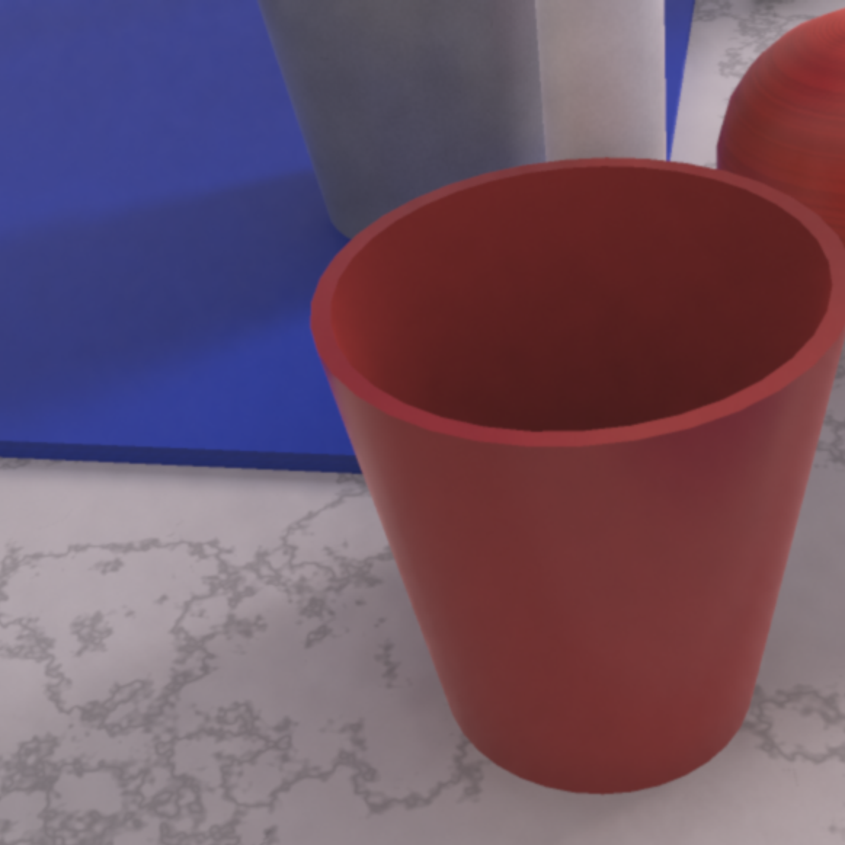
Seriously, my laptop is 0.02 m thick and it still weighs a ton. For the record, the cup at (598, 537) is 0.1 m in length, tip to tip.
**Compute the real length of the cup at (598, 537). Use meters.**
0.1 m end to end.

